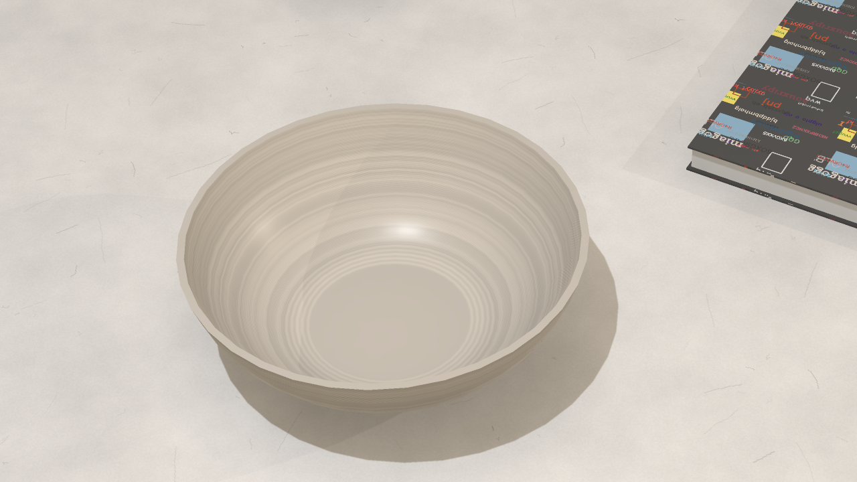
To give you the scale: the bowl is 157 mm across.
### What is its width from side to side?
157 mm

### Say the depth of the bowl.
about 760 mm

